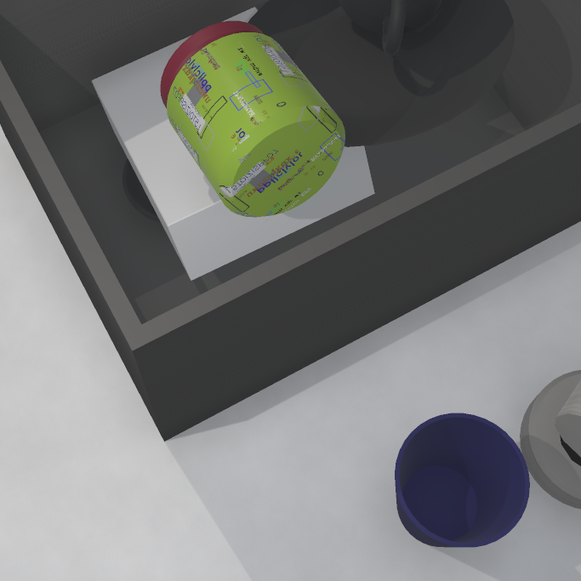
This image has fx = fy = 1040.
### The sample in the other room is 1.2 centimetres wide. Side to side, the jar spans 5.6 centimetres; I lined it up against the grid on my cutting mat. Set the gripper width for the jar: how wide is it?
5.6 centimetres

